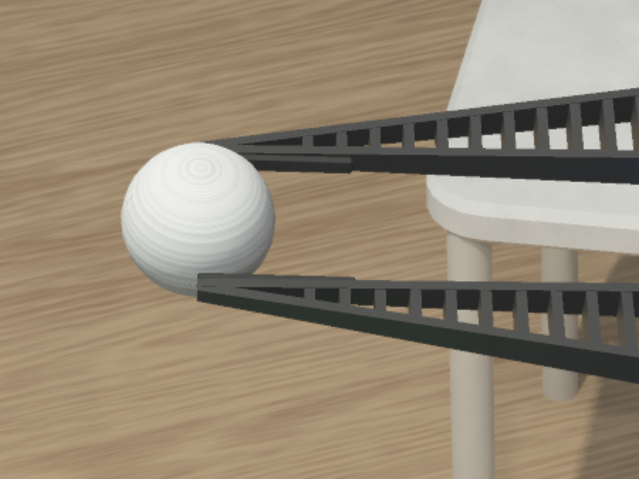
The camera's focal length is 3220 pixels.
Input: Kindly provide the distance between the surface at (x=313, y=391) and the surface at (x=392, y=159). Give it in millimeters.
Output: 1721
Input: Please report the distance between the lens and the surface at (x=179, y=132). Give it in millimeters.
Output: 2871
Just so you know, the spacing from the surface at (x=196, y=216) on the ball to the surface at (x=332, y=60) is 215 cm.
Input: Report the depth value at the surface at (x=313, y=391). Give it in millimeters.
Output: 2563
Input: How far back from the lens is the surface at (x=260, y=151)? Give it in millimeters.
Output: 846
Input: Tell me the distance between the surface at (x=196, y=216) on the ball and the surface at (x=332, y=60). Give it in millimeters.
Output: 2150
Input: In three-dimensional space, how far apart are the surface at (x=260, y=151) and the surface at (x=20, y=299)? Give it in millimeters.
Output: 1850
